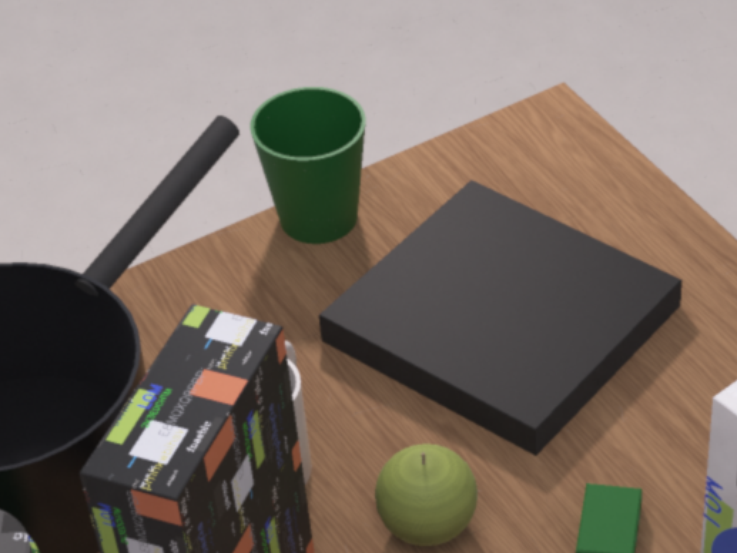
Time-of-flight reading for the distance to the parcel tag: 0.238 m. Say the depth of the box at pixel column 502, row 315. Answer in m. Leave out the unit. 1.526
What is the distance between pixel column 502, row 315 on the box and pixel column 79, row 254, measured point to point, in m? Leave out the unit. 1.553
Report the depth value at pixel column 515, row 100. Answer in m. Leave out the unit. 3.185
